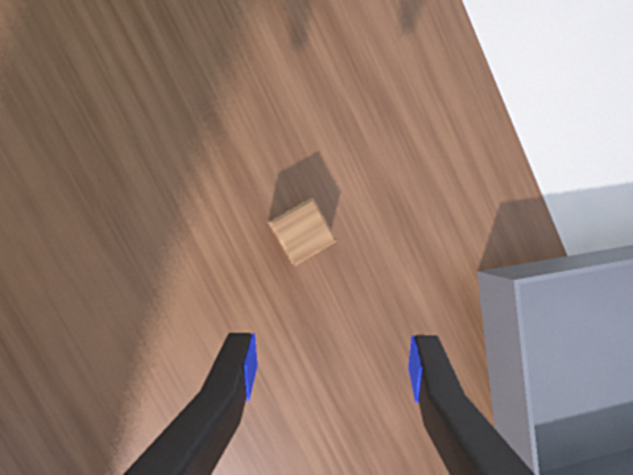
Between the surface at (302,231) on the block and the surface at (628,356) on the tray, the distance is 240 mm.
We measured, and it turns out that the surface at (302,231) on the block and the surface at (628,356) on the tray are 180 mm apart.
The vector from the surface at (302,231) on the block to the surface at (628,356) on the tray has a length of 180 mm.
